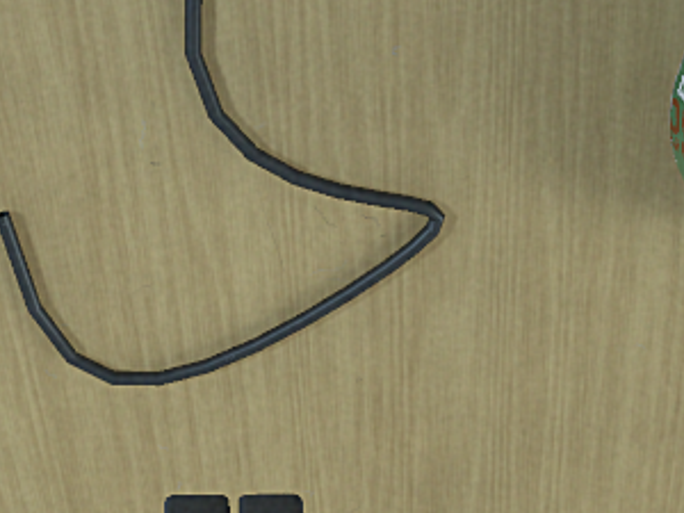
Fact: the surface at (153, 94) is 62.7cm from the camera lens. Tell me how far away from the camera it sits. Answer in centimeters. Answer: 62.7cm
